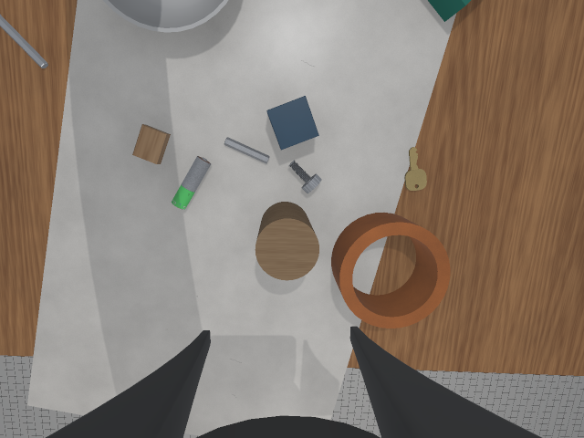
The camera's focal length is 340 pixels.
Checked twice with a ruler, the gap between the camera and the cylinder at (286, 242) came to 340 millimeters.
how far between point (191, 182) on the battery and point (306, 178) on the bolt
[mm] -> 142 millimeters
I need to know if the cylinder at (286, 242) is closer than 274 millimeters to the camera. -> no
